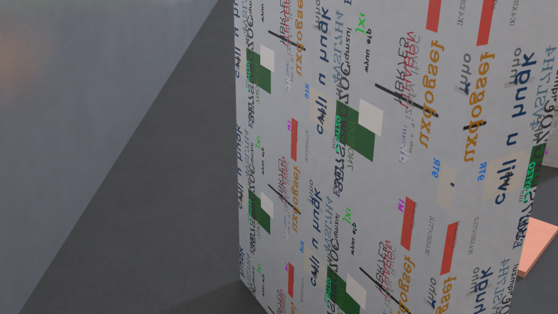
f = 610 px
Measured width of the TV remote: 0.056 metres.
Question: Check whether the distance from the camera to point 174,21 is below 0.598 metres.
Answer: No

